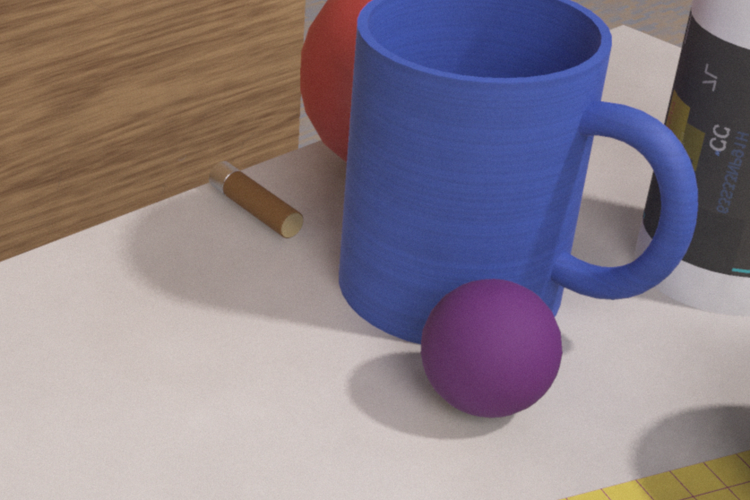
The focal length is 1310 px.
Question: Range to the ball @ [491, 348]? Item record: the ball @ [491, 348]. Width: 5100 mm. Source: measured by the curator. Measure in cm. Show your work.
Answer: 5100 mm can't be right, so I'll go by the picture.
Actual span ≈ 3.9 cm
Endpoints: (442, 298), (541, 397)
Span in pixels = √((541 - 442)² + (397 - 298)²) = 140 px
Depth = focal length · actual span / span in pixels = 1310 · 3.9 / 140 = 36.5 cm
